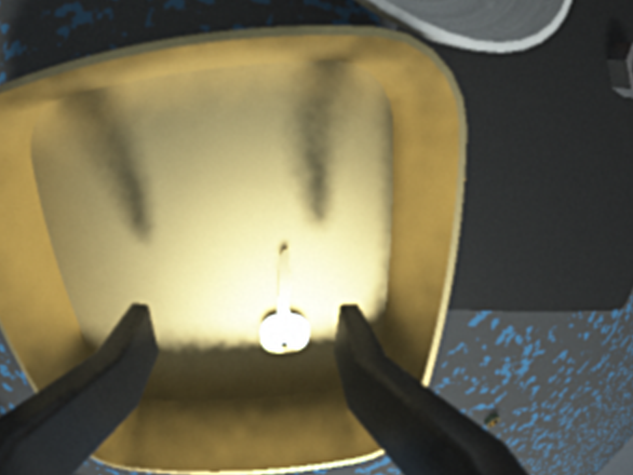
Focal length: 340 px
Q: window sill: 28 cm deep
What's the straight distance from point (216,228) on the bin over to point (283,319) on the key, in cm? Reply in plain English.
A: Going straight from point (216,228) on the bin to point (283,319) on the key covers 5.3 centimetres.
